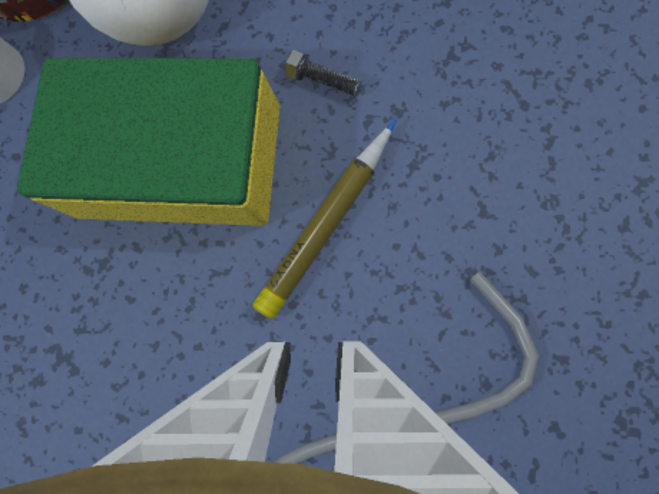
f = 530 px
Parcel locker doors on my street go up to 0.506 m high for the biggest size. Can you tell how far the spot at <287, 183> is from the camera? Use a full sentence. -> In camera coordinates, the spot at <287, 183> has a depth of 0.252 m.
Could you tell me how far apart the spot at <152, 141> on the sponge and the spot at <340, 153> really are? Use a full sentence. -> The segment joining the spot at <152, 141> on the sponge and the spot at <340, 153> has a length of 0.083 m.
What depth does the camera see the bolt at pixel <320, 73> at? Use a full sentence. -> The distance from the camera to the bolt at pixel <320, 73> is 0.251 m.
